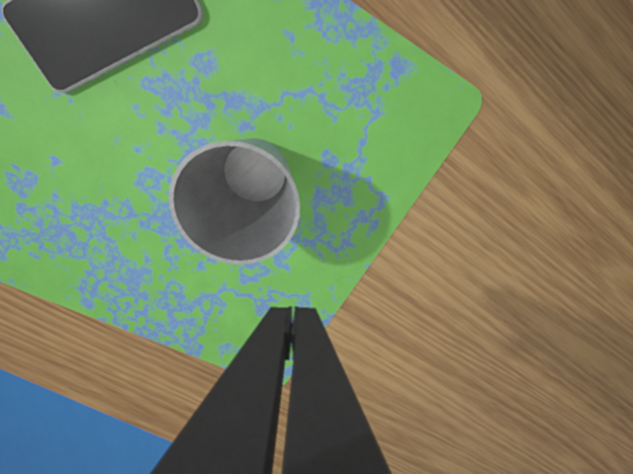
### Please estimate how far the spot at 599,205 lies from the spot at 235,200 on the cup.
372 mm or so.

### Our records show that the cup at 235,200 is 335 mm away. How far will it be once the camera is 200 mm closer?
Going by the figure you gave, it's 135 mm.

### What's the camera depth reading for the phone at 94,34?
282 mm.

